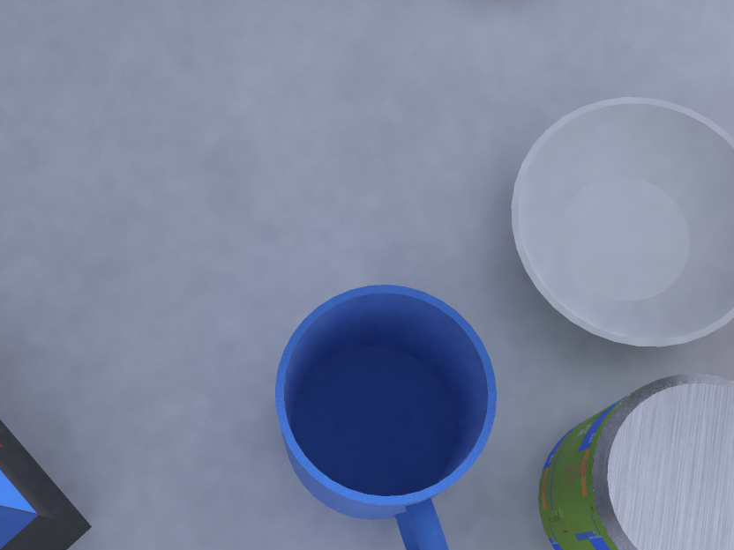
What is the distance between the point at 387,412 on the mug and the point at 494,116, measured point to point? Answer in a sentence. That's roughly 5.8 inches.
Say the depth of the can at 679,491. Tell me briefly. Somewhere near 15.6 inches.
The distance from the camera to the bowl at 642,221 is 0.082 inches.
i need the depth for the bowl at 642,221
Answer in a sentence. Roughly 20.9 inches. The 0.082 inches figure must have the wrong number or unit.
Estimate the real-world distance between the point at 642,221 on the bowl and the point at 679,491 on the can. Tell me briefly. Roughly 6.6 inches in a straight line.
